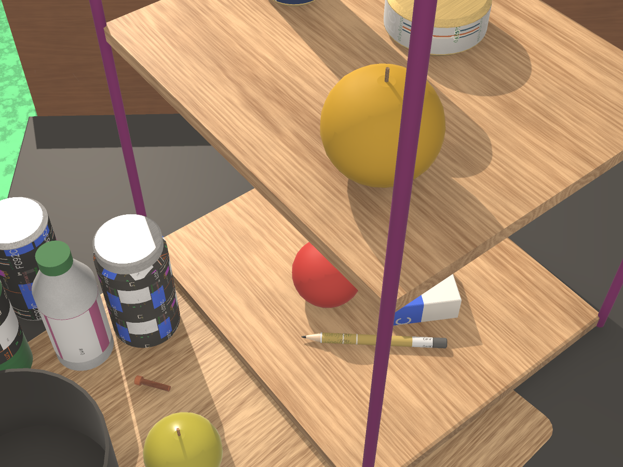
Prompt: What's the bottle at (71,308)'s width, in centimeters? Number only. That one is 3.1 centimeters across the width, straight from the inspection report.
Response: 3.1

